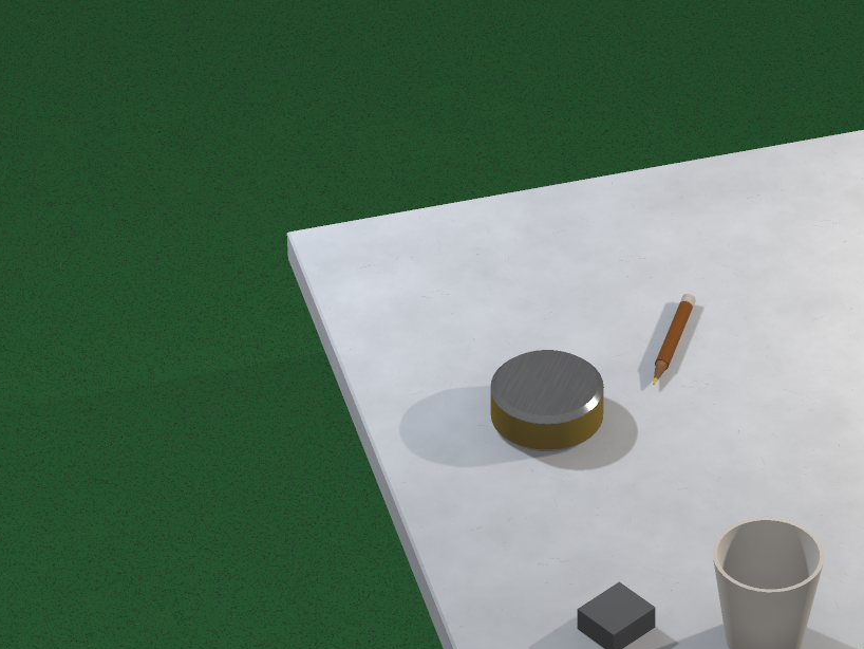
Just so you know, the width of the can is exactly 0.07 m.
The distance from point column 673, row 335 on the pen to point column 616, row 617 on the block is 0.27 m.
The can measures 0.07 m across.
